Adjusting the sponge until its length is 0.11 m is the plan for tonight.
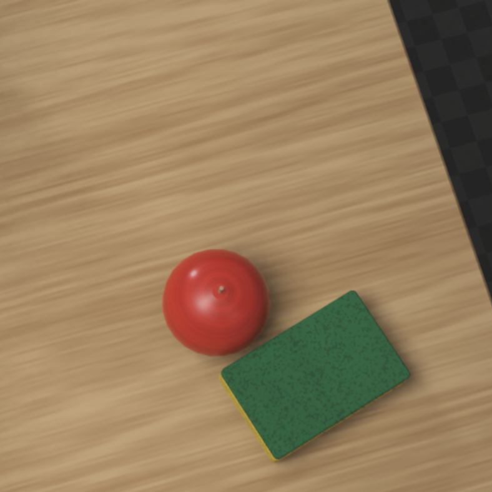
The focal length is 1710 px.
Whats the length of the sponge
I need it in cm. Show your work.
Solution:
Distance from the camera ≈ 111.0 cm
Opposite edges: (244, 419), (382, 332)
Span in the image = √((382 − 244)² + (419 − 332)²) = 163 px
Real span = distance from the camera × span in the image ÷ focal length = 111.0 × 163 ÷ 1710 = 10.6 cm
